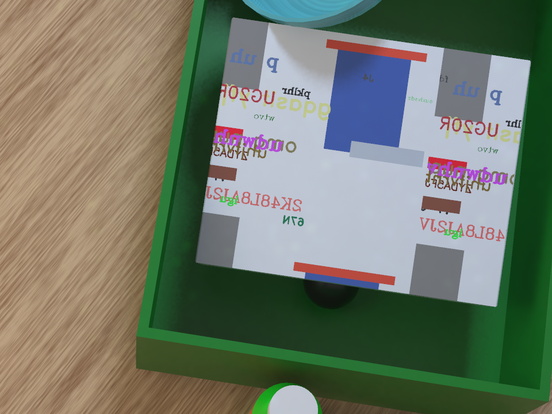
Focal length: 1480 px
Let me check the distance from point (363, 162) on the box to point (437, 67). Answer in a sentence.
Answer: I get 3.1 inches.
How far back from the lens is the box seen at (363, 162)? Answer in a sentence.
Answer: Its depth is about 37.8 inches.
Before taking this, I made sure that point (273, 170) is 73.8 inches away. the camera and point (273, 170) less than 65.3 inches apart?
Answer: no
